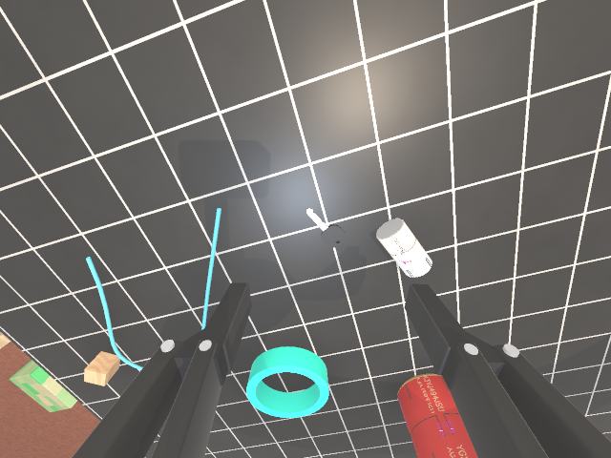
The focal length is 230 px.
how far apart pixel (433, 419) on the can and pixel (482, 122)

12 in

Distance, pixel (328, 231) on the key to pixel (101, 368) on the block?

12 in

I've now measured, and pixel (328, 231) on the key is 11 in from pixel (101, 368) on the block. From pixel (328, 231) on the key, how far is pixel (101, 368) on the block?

11 in

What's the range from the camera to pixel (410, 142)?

7 in

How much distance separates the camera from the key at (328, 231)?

8 in

